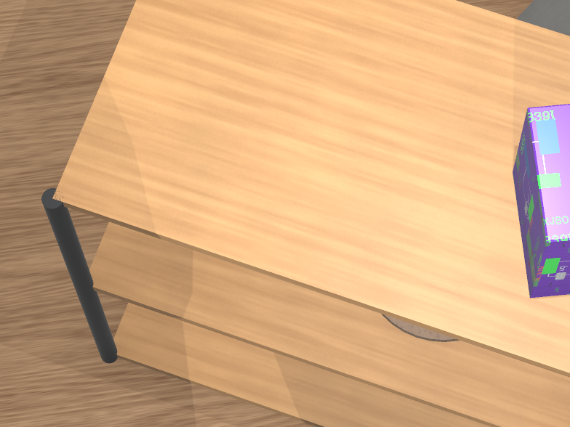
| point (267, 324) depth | 44.5 inches. |
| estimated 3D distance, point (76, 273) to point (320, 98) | 6.8 inches. |
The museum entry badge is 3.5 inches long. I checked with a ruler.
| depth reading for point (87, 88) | 52.5 inches. |
